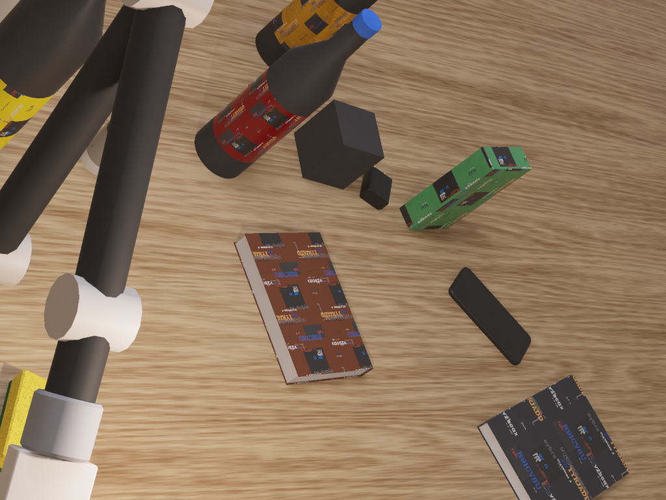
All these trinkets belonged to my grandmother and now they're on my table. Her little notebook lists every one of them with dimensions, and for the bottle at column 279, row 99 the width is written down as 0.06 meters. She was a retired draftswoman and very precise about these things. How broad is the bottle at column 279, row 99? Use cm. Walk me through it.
Real size = 6.0 cm (given)
Answer: 6.0 cm
